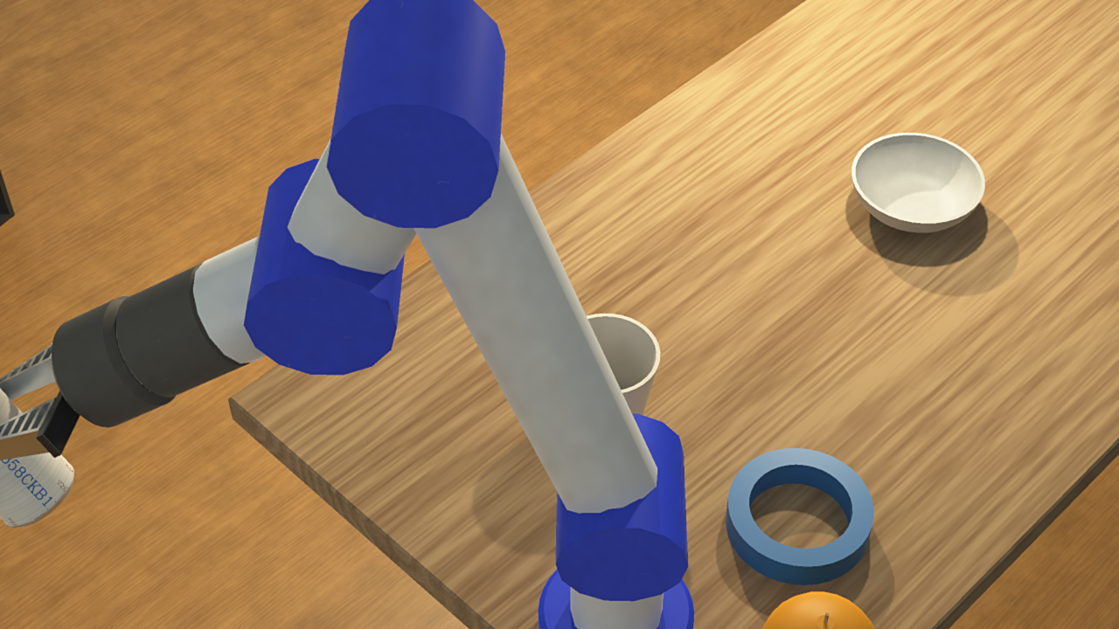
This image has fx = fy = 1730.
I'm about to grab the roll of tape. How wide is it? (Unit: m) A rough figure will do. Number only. 0.1
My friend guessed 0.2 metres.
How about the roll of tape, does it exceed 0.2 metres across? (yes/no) No
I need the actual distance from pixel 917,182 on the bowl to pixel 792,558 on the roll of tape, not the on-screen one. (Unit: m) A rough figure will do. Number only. 0.4
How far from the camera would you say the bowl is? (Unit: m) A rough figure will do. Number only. 1.5
